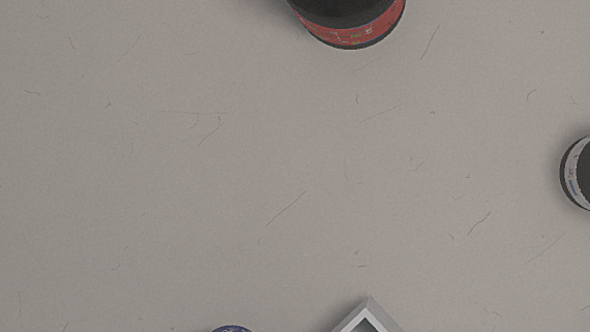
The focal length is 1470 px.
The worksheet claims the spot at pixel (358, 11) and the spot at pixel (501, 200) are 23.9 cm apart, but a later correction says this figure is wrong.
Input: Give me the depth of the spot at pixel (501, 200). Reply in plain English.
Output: The camera is 113.5 cm from the spot at pixel (501, 200).
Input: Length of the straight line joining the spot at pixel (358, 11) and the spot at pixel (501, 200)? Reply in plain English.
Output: The distance is about 28.1 cm.
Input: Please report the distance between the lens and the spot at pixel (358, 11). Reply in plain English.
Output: 91.3 cm from the camera.
